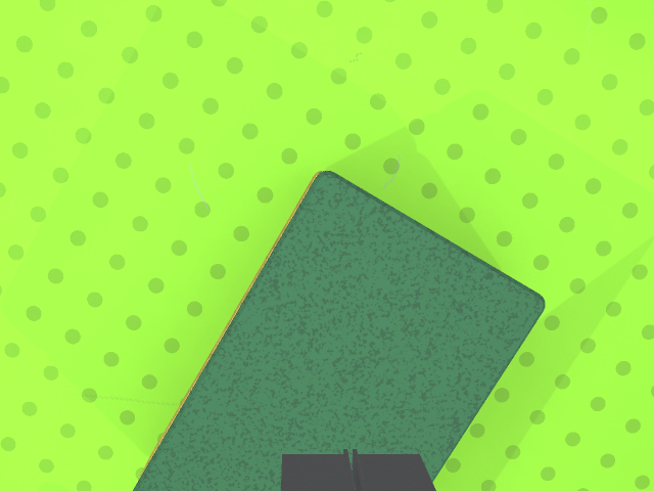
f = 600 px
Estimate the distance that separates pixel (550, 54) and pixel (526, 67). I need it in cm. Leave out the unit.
0.7

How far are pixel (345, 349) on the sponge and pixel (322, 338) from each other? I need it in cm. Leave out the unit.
0.7

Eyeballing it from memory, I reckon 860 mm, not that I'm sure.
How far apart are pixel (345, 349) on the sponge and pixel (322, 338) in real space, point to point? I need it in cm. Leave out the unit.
0.7

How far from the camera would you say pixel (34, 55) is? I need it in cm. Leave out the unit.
16.5

